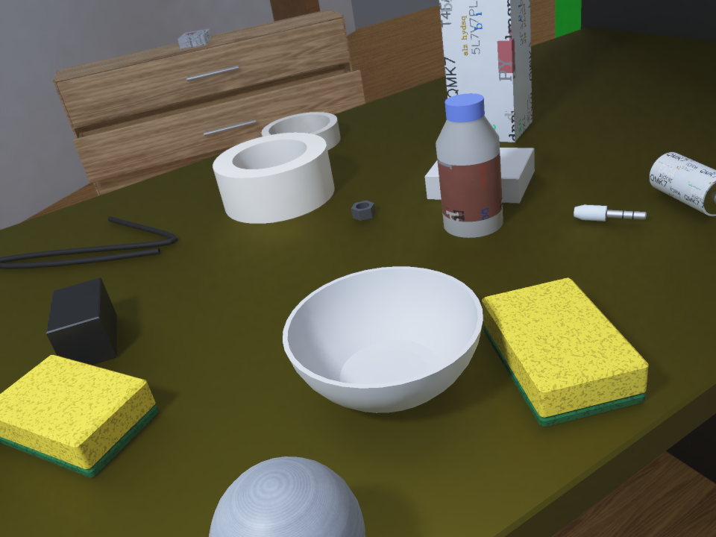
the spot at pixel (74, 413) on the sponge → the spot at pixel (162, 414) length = 2.1 inches
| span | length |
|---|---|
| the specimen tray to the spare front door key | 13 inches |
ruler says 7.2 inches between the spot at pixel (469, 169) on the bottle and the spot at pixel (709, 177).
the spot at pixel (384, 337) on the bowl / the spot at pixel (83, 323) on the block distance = 8.2 inches
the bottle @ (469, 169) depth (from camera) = 20.1 inches
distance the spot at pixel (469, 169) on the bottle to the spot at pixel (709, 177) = 7.2 inches
